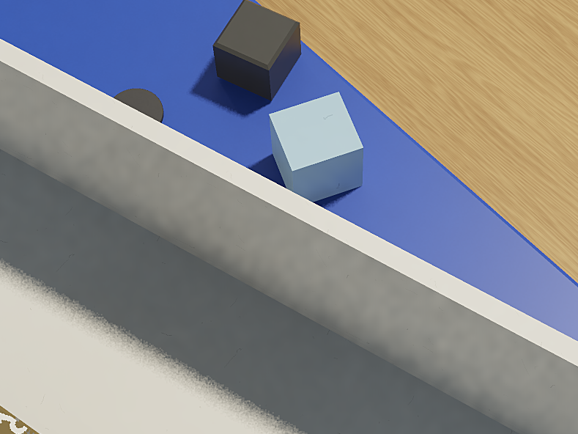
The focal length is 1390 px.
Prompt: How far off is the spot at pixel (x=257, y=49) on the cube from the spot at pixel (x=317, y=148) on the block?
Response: Approximately 48 mm.

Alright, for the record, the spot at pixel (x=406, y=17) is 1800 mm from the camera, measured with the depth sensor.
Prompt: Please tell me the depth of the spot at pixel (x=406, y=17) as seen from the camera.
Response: It's 1800 mm.

